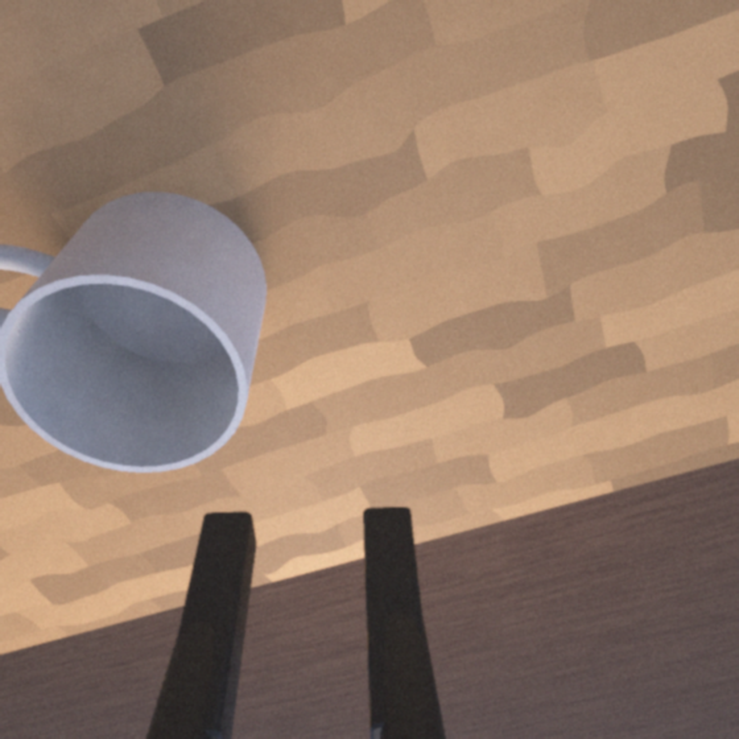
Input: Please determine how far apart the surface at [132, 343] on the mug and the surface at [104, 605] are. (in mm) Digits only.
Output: 212
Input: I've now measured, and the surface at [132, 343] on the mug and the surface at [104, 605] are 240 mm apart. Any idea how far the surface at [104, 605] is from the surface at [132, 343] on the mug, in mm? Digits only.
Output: 240
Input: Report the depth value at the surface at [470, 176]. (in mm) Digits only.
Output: 305
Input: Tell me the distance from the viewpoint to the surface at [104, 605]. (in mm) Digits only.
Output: 479
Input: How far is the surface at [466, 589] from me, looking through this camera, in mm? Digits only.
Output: 1974
